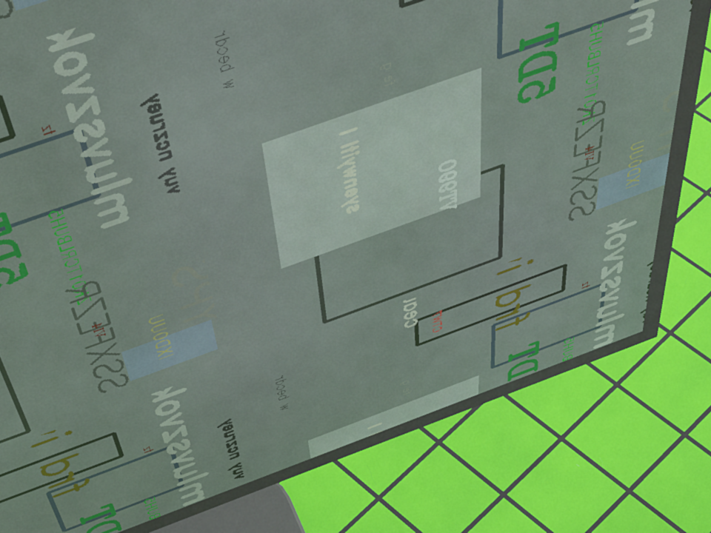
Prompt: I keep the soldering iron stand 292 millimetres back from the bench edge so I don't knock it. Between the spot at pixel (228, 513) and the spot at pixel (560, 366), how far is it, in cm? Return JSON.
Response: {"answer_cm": 21.9}

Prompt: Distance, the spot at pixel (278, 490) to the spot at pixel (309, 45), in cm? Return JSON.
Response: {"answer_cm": 40.3}

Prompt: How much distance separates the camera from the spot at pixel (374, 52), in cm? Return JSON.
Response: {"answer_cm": 54.5}

